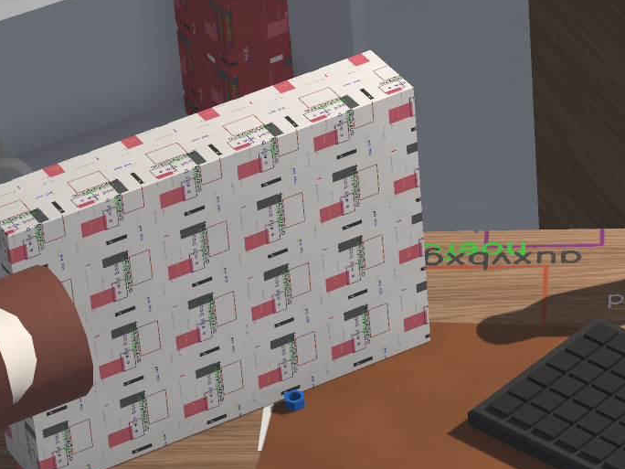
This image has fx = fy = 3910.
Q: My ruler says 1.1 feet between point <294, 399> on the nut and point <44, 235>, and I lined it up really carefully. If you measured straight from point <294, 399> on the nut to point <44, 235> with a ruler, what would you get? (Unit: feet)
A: 1.1
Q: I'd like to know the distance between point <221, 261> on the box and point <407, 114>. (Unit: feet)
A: 0.7
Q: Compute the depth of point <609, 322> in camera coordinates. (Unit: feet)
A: 11.4
